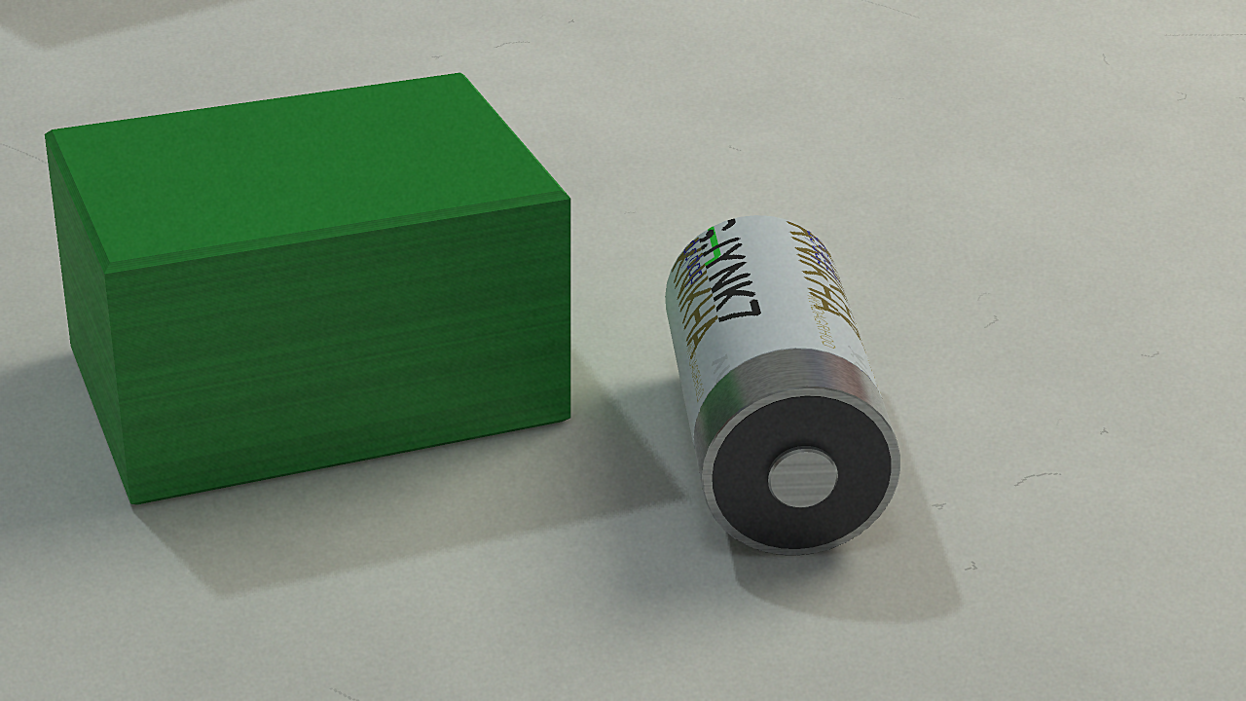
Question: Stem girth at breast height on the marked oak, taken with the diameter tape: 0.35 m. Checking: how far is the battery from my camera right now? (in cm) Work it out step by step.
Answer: Real size ≈ 2.5 cm
Edge pixels: (686, 408), (868, 362)
Size in the image = √((868 − 686)² + (408 − 362)²) = 188 px
Focal length ≈ 2280 px
Distance = focal length × real size ÷ size in the image = 2280 × 2.5 ÷ 188 = 30.3 cm
